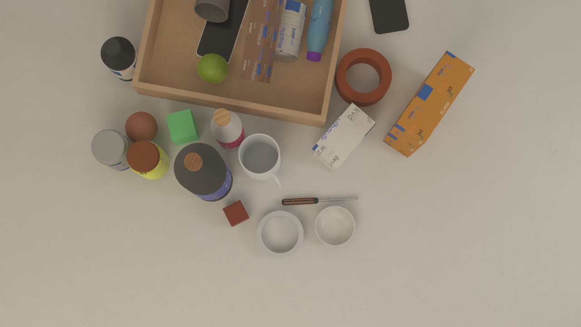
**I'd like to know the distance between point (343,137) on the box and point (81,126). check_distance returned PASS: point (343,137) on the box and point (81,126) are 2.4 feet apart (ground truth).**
2.4 feet.

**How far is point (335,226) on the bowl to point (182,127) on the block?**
1.6 feet.

